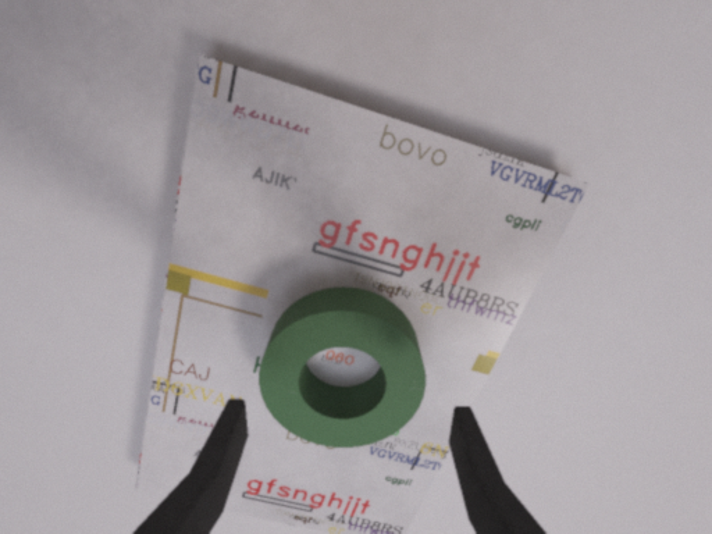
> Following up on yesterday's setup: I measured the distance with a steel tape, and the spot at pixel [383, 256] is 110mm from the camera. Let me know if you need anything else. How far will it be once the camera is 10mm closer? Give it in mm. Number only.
100
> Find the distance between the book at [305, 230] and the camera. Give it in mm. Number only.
107
